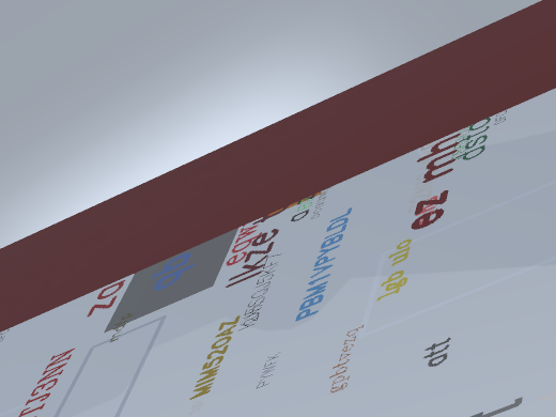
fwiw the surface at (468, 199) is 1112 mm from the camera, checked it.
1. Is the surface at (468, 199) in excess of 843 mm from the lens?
yes
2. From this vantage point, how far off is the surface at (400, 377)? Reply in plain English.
Depth: 949 mm.
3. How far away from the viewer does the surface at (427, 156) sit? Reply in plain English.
Depth: 1215 mm.
